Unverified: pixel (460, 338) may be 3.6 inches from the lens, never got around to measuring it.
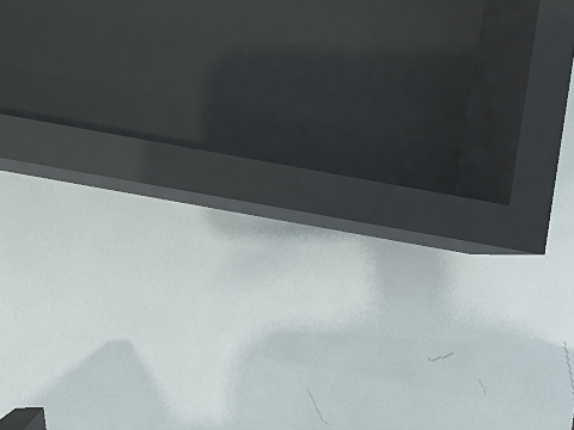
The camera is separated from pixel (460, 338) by 4.5 inches.
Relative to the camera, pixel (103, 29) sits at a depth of 4.6 inches.
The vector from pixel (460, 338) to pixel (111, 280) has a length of 2.9 inches.
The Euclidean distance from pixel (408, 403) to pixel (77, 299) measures 2.8 inches.
